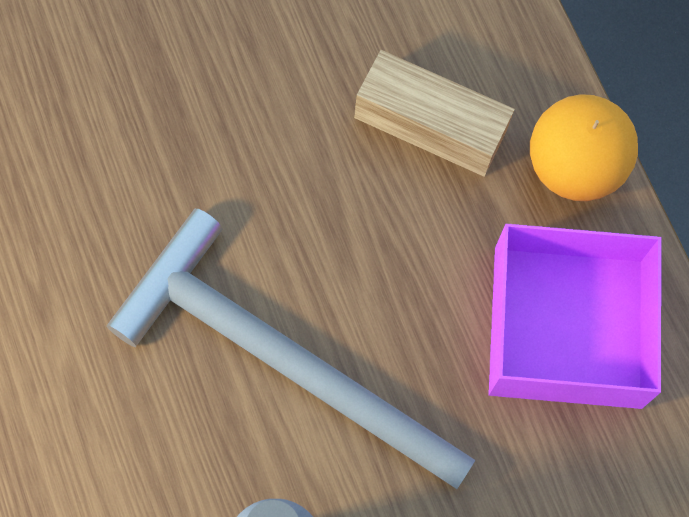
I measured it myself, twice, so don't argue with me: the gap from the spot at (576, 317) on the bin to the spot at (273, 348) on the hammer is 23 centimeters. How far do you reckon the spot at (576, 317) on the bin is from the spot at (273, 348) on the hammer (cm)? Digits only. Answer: 23
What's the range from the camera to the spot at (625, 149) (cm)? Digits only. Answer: 98.3
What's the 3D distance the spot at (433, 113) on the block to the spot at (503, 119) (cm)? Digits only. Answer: 5.4
